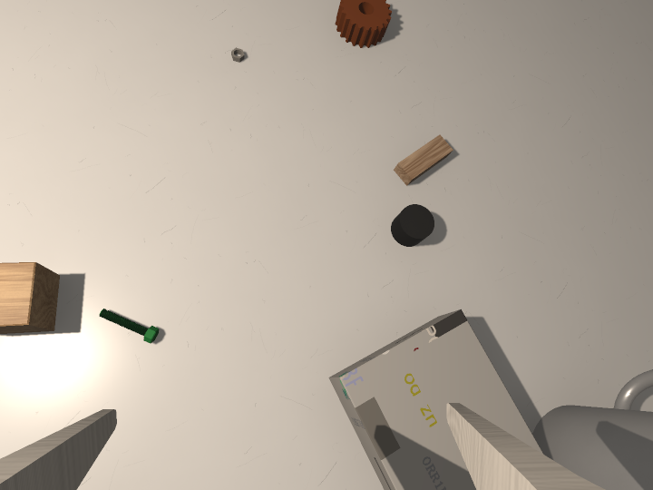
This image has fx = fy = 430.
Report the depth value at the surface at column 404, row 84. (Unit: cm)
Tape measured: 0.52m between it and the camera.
That's 52 centimetres.

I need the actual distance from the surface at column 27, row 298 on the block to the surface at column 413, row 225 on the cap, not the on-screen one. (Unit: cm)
33.8 centimetres

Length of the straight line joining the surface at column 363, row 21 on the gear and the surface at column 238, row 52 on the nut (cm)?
It comes to 14.8 centimetres.

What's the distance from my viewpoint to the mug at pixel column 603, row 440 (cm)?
Depth: 34.5 centimetres.

